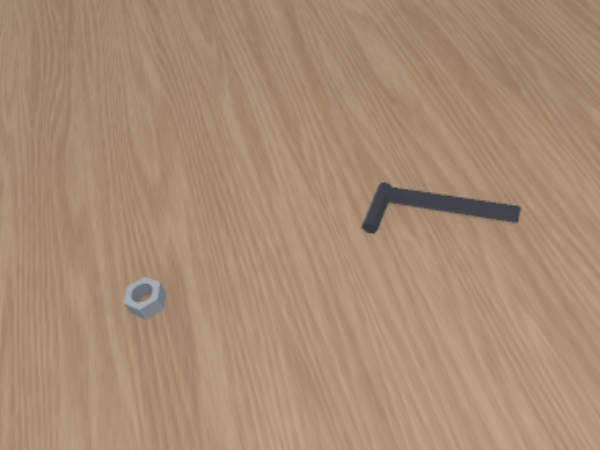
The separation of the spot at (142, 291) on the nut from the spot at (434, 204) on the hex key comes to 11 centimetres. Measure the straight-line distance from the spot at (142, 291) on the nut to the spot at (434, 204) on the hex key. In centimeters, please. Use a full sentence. The direct distance between the spot at (142, 291) on the nut and the spot at (434, 204) on the hex key works out to 11 cm.
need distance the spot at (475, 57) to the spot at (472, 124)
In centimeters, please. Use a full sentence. A string stretched from the spot at (475, 57) to the spot at (472, 124) would measure 4.4 cm.
